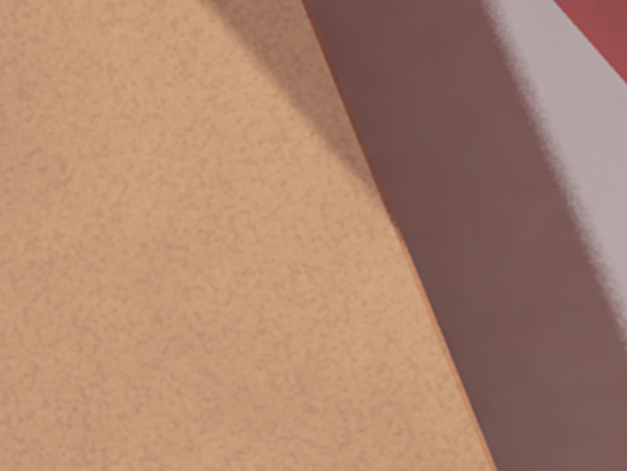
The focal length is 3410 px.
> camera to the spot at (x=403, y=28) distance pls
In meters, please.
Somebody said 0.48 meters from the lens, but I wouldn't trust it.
0.484
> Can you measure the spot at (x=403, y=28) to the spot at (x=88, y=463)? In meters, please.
0.095
